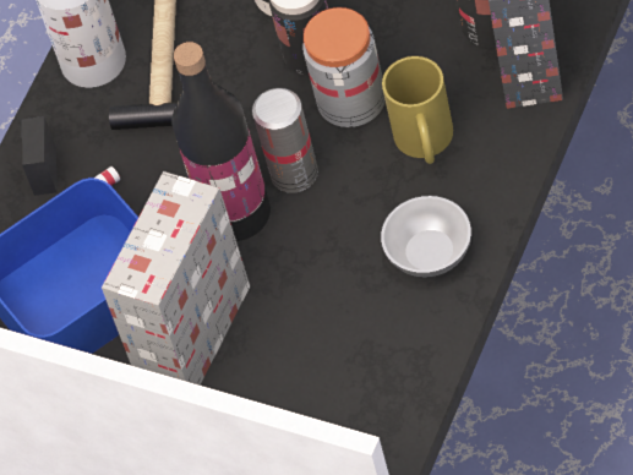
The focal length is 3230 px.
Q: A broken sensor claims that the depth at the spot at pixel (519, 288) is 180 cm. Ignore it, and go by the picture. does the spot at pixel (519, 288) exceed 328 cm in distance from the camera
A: yes
